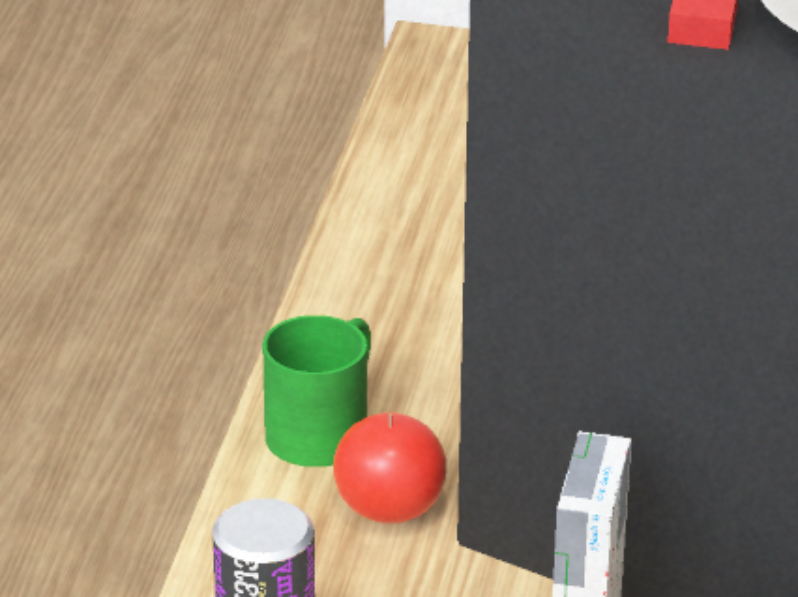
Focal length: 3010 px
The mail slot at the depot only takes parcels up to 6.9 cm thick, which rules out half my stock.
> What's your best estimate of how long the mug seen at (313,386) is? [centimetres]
11 cm
